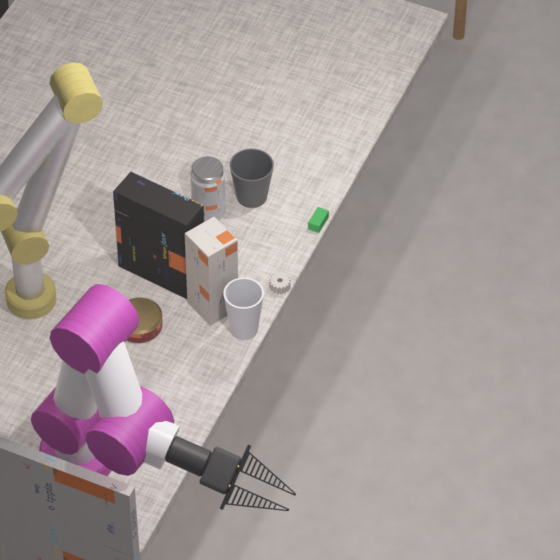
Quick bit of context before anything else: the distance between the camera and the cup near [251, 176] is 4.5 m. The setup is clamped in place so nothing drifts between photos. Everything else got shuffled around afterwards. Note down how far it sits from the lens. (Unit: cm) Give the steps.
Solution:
Distance from the camera = 450.0 cm (from the question)
There's nothing to calculate: the depth is 450.0 cm.
